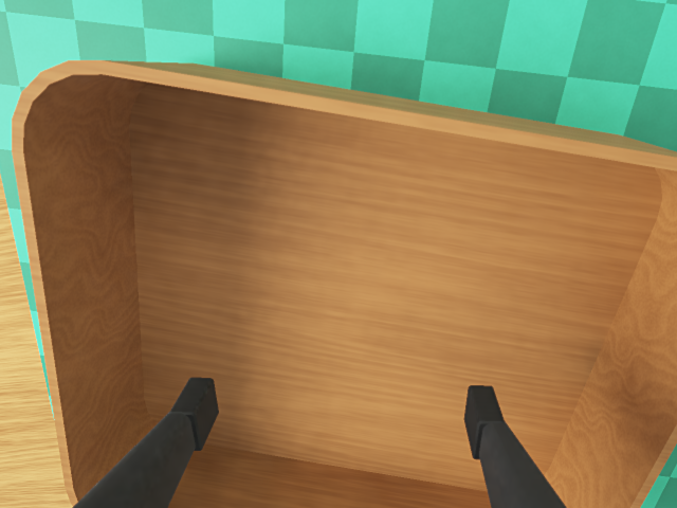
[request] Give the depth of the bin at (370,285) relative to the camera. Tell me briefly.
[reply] The distance between the lens and the bin at (370,285) is 171 millimetres.
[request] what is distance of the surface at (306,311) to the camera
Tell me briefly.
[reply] Along the camera's viewing axis, the surface at (306,311) is 179 millimetres out.
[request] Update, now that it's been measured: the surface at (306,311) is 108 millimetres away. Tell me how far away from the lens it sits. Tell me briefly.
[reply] The distance between the lens and the surface at (306,311) is 108 millimetres.
